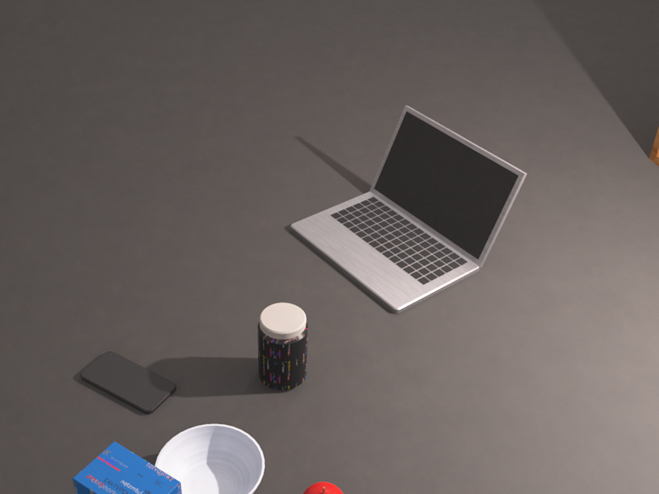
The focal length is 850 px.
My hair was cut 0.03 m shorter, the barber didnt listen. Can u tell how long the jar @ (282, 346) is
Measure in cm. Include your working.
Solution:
Depth ≈ 127.0 cm
Endpoints: (282, 303), (282, 389)
Apparent size = 389 − 303 = 86 px
Physical size = depth × apparent size ÷ focal length = 127.0 × 86 ÷ 850 = 12.8 cm
